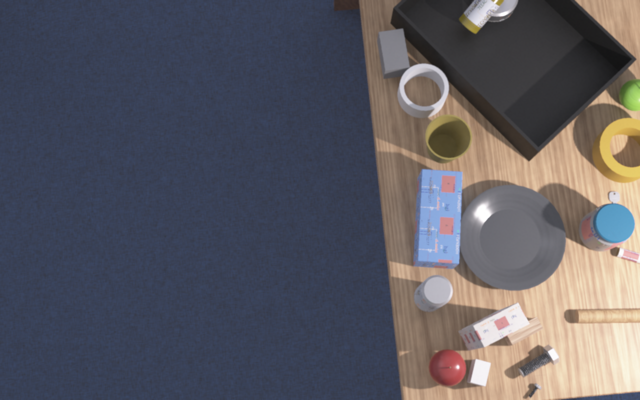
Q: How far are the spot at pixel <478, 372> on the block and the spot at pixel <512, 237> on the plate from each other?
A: approximately 0.26m
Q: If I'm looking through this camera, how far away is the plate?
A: approximately 1.67m
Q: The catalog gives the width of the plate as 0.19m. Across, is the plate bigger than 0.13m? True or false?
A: true
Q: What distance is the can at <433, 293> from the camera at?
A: approximately 1.49m
